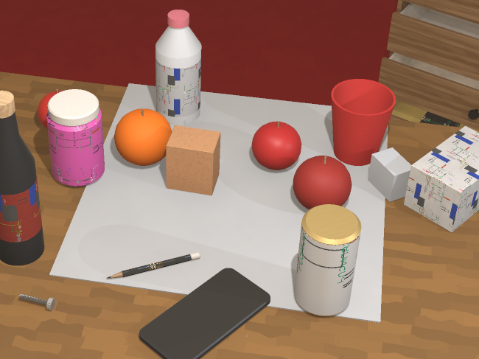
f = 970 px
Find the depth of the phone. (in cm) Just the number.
111.5
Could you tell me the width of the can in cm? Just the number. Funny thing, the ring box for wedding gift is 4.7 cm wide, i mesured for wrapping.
6.5
